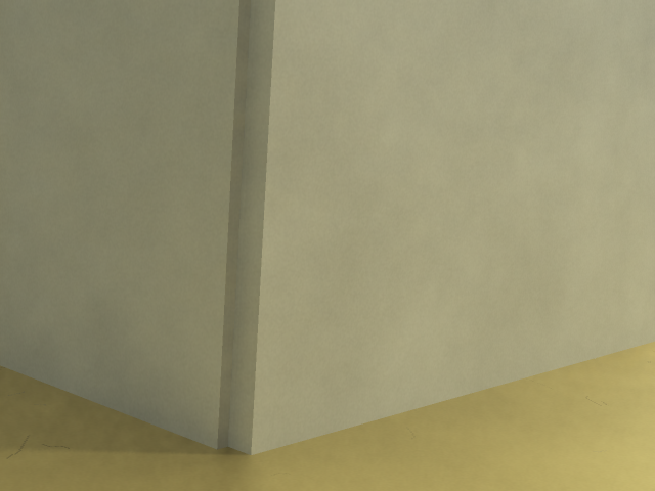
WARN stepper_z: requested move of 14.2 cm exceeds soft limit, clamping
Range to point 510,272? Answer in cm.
31.2 cm

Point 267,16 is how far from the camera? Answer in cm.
22.4 cm

